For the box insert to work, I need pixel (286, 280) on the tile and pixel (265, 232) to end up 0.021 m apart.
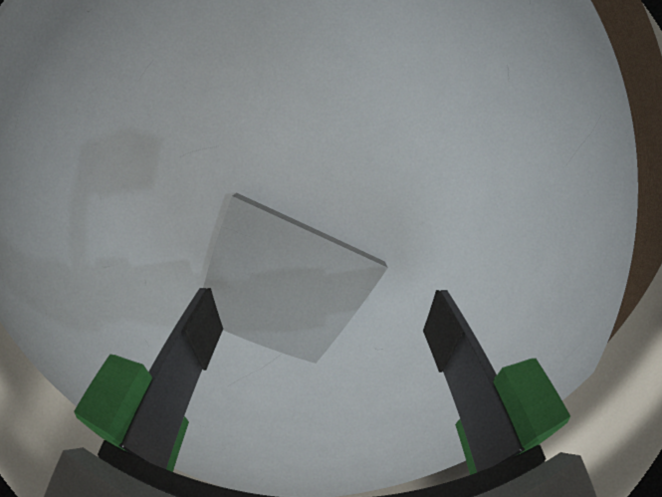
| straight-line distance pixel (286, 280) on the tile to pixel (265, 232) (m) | 0.025 |
